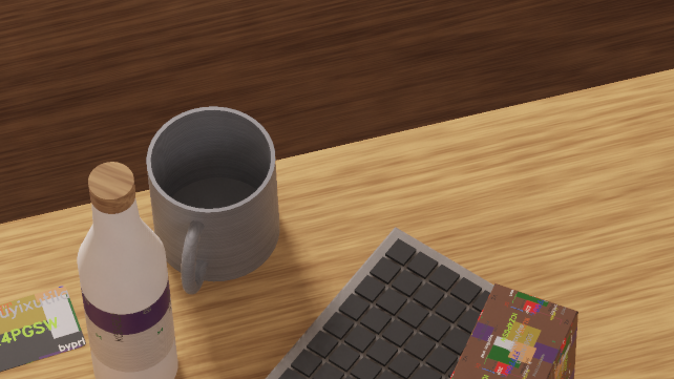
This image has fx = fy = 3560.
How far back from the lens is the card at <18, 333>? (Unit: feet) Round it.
8
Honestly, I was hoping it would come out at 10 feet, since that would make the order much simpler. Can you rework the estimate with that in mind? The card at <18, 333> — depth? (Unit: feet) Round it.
8
